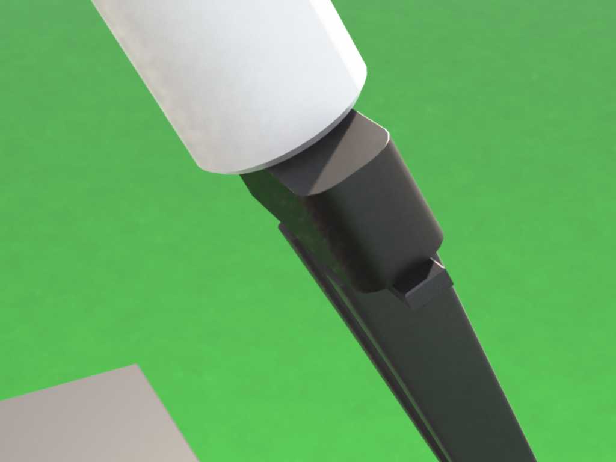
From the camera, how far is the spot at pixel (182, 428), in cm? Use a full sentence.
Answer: Seen from the camera, the spot at pixel (182, 428) lies at a depth of 209.5 cm.
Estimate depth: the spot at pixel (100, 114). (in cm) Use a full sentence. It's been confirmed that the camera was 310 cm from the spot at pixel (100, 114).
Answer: The spot at pixel (100, 114) sits 310 cm from the camera.
